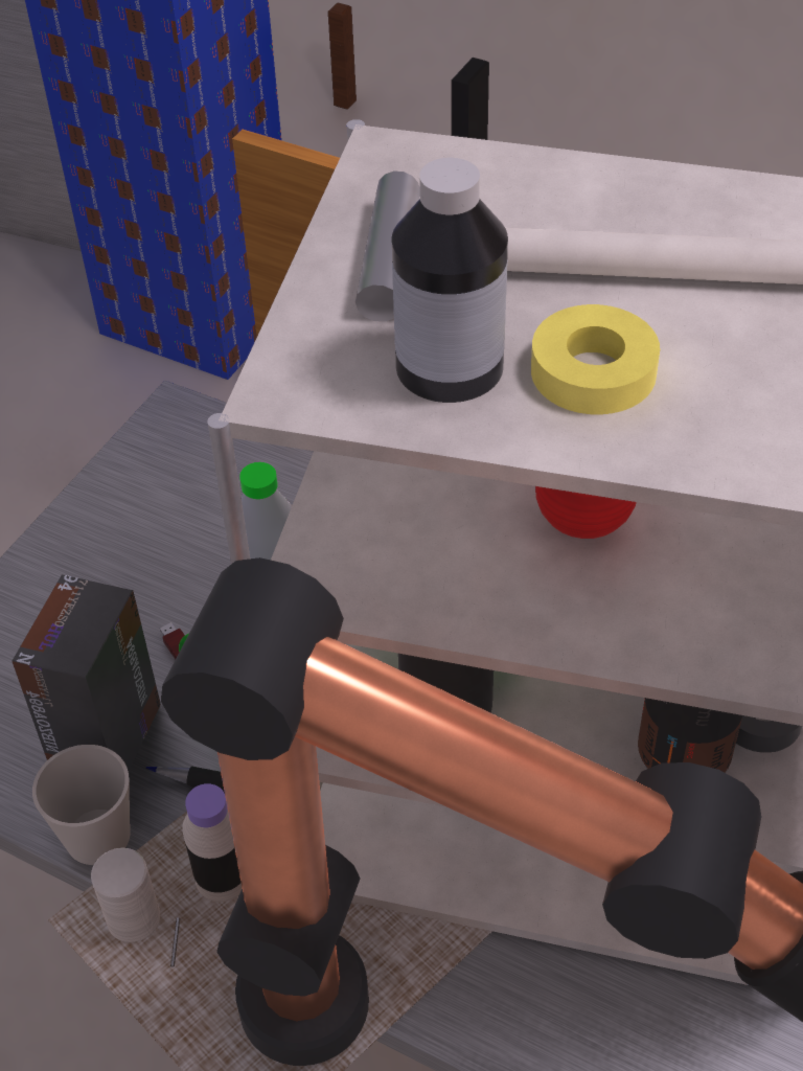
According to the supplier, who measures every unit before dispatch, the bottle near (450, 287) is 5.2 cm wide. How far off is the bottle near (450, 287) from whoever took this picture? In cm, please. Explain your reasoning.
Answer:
Physical span ≈ 5.2 cm (your figure)
Edge pixels: (393, 280), (506, 280)
Span in the image = 506 - 393 = 113 px
Focal length ≈ 1520 px
Depth = focal length × physical span / span in the image = 1520 × 5.2 / 113 = 69.9 cm
